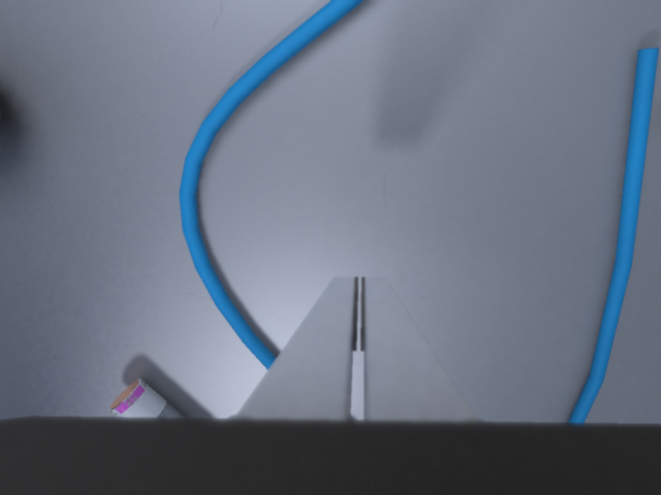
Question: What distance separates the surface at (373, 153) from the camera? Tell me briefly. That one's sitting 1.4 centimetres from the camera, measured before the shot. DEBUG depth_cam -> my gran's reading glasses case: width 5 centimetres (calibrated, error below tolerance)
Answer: I think there's been a mix-up: it looks like 18.1 centimetres, not 1.4 centimetres.

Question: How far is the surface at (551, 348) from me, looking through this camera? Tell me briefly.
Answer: The depth is 20.8 centimetres.

